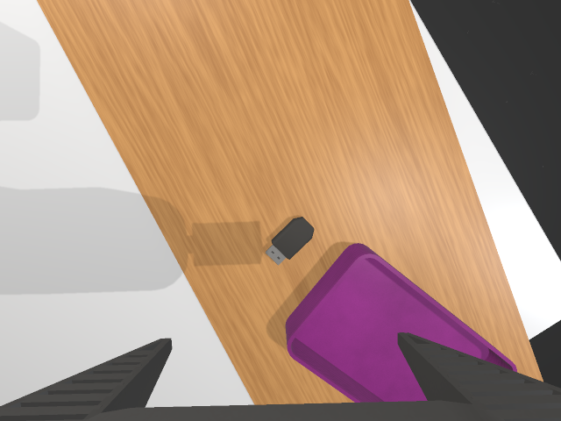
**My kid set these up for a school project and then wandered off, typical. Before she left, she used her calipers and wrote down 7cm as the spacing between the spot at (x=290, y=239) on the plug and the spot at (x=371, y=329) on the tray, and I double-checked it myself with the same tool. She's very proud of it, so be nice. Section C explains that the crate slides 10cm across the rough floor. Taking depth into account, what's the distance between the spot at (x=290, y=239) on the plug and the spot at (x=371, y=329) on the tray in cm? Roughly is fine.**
7cm.

